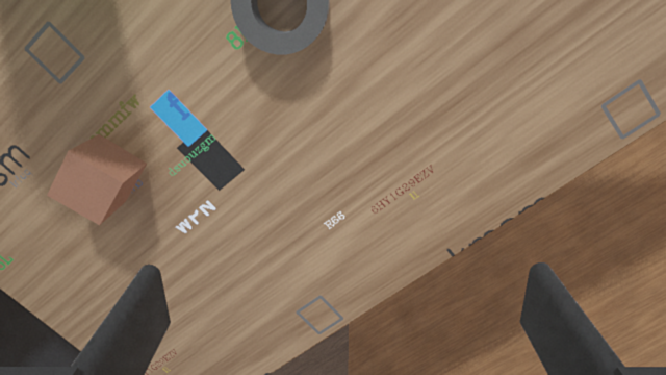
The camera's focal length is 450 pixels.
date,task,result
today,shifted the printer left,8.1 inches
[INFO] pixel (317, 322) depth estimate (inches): 14.4
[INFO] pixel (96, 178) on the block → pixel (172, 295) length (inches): 4.8
